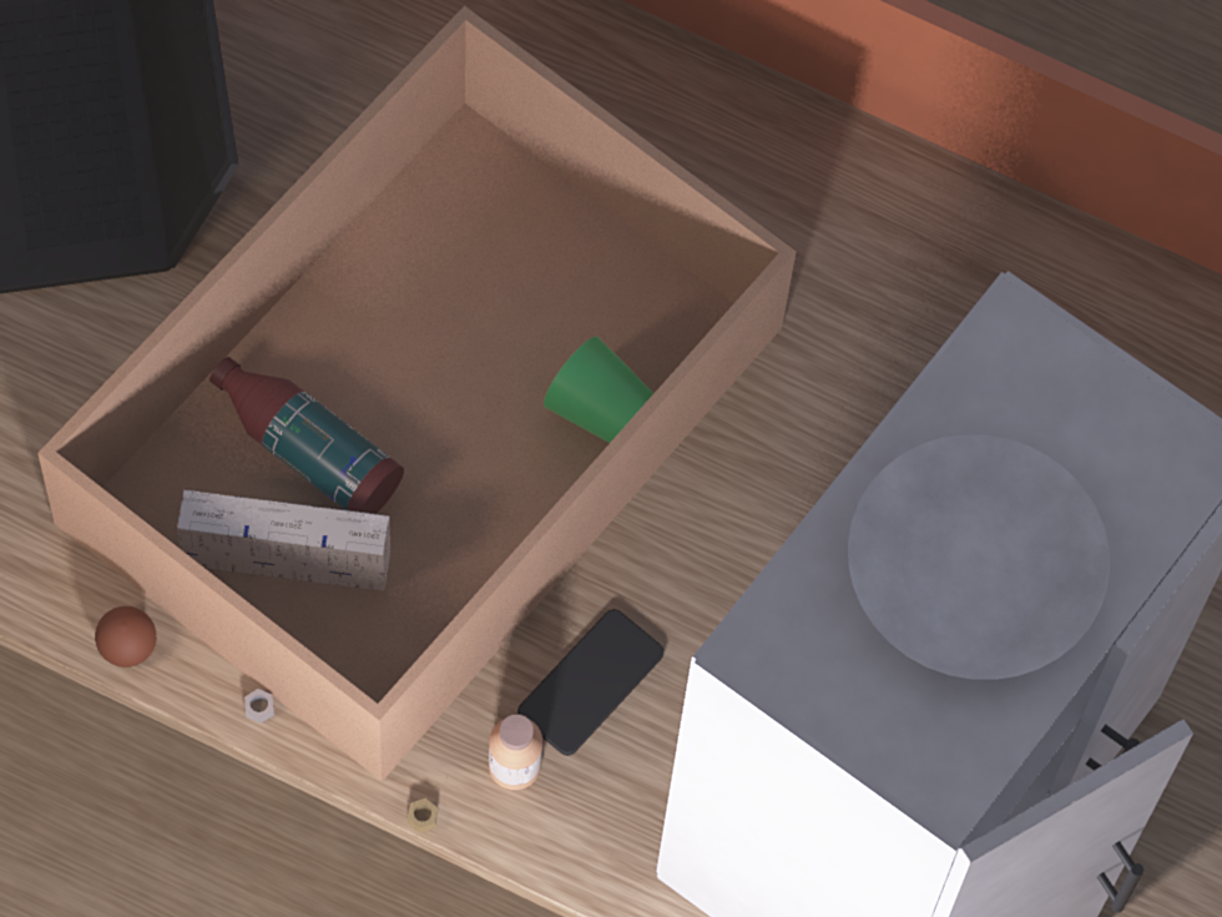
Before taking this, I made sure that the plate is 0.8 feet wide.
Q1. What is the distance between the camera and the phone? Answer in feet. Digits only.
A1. 14.6

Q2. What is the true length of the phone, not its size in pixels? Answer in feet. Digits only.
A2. 0.5

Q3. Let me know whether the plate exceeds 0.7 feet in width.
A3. Yep.

